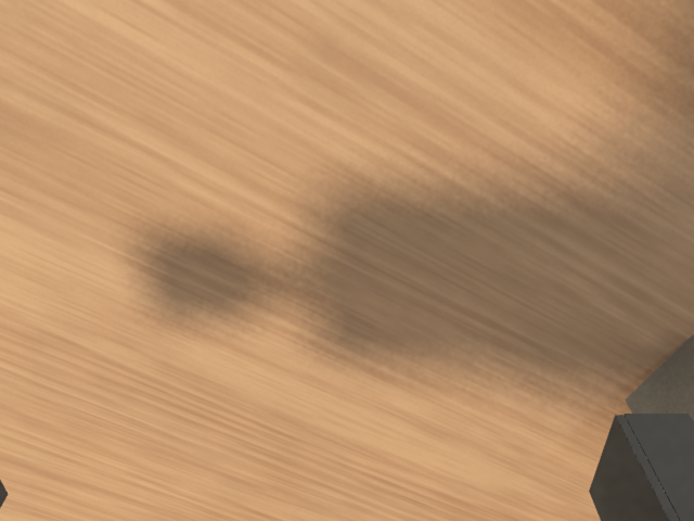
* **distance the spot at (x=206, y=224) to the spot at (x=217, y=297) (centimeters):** 2.3
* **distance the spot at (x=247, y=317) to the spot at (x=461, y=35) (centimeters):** 9.1
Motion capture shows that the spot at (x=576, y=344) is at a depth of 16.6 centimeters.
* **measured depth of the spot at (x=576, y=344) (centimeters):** 16.6
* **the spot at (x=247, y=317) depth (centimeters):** 16.3
